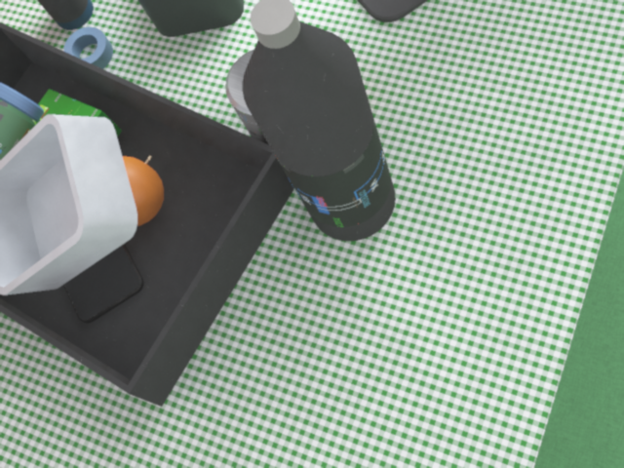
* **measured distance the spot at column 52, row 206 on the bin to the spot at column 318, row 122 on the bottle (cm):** 33.2
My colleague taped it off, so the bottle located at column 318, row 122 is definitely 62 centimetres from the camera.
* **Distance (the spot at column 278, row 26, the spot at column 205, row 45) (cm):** 45.1
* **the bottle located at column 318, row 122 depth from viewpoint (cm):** 62
